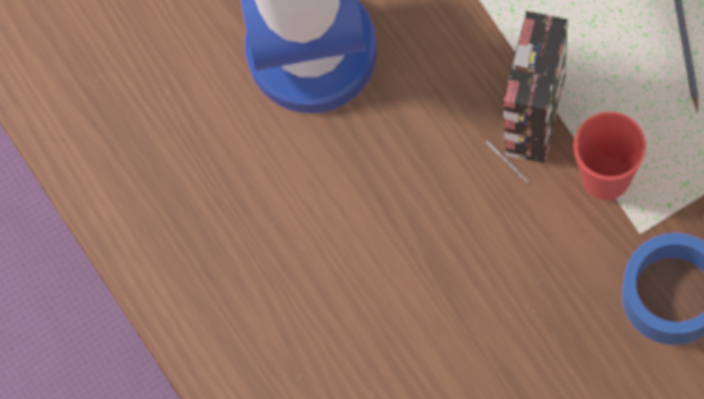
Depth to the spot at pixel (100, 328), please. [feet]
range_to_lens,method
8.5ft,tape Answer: 8.5ft
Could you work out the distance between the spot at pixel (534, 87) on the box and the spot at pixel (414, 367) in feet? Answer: About 0.9ft
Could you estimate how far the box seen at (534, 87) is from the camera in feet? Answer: About 6.2ft
